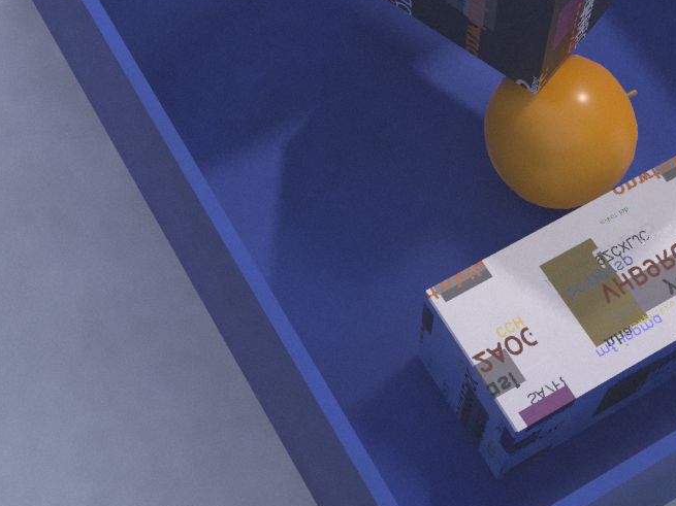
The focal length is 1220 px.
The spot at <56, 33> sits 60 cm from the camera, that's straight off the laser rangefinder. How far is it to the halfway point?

30 cm

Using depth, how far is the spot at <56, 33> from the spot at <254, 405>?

21 cm

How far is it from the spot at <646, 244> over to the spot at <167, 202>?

19.6 cm

